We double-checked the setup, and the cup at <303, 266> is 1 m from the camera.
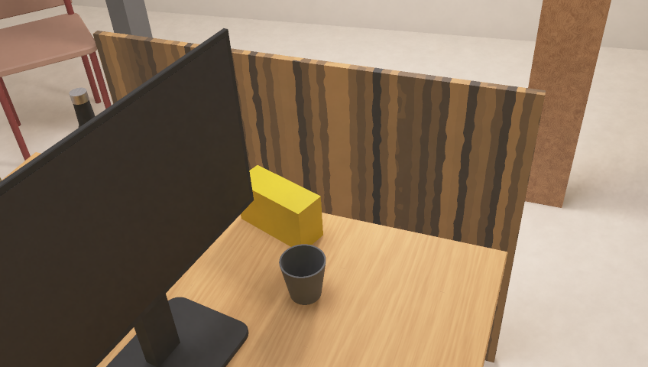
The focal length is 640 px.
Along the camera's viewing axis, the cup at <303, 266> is 1 m out.
